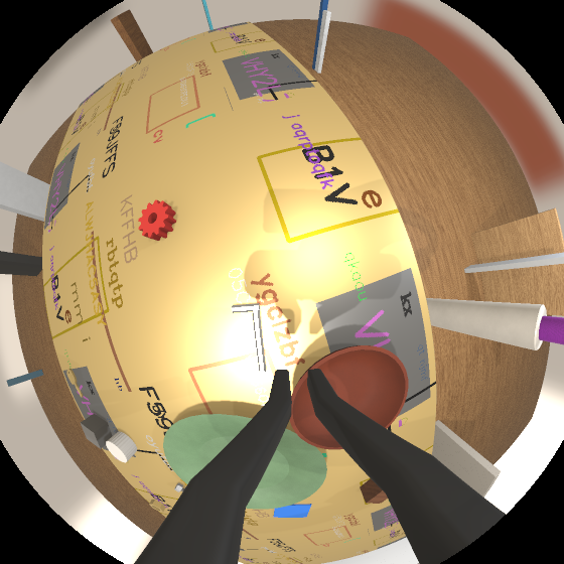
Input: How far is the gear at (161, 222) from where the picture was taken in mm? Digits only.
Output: 145
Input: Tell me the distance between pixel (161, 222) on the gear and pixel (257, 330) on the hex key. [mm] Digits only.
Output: 122
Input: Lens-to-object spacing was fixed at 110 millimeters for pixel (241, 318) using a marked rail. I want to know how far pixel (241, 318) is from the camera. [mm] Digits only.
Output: 110
